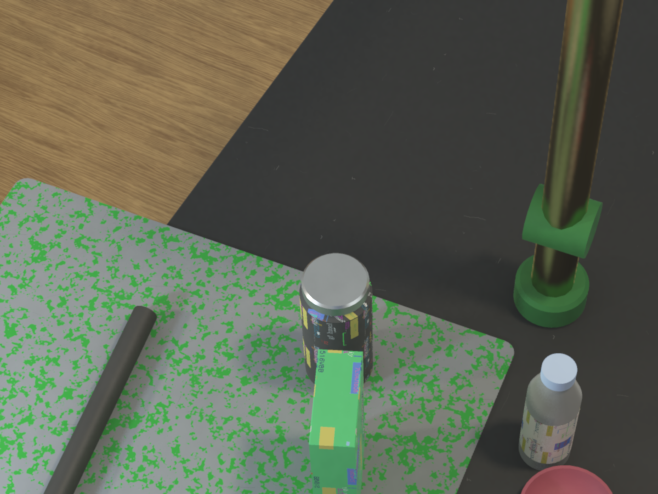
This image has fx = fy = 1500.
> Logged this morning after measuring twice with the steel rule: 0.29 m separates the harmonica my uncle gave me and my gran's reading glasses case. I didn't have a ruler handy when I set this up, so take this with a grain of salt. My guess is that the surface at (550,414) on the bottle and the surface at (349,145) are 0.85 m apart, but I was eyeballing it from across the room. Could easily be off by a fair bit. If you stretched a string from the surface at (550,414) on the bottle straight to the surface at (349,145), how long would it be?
0.44 m
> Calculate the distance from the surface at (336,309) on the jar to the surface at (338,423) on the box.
0.12 m
